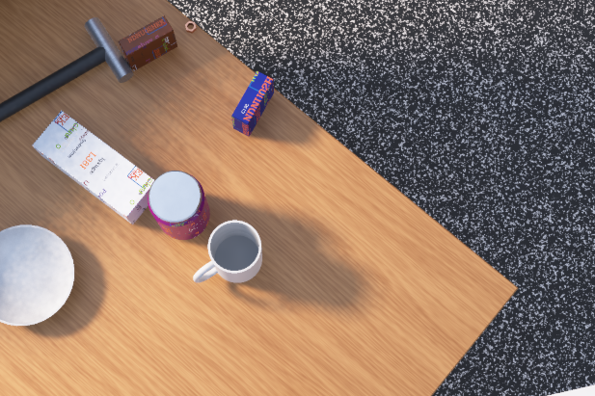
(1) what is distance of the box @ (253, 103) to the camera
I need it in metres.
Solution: That's 1.43 metres.
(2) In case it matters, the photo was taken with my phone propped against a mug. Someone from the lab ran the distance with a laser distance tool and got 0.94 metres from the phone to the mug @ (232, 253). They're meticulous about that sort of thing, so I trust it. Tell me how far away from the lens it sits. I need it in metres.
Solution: The camera is 0.94 metres from the mug @ (232, 253).
